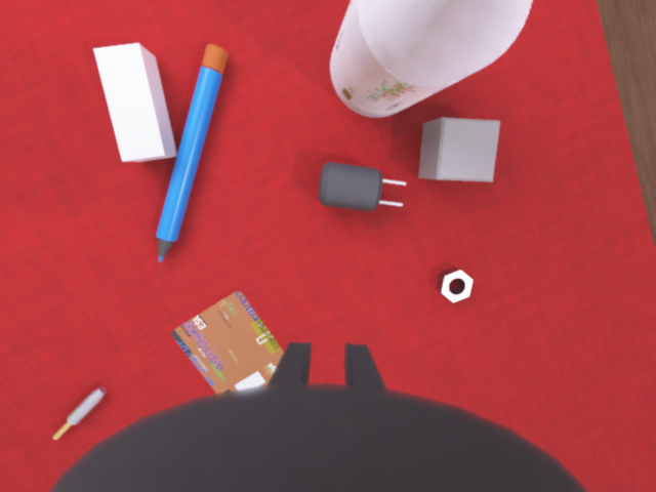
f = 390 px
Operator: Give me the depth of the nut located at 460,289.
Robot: 26 cm
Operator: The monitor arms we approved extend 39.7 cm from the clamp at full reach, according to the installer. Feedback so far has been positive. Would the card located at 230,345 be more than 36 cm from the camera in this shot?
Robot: No
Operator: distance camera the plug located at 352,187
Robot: 21.7 cm
